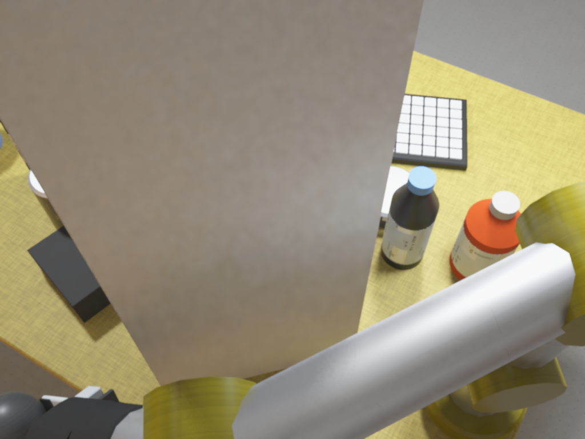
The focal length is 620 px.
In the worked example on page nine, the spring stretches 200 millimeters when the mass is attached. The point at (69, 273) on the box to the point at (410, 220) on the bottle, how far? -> 410 millimeters
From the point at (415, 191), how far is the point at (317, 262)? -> 198 millimeters
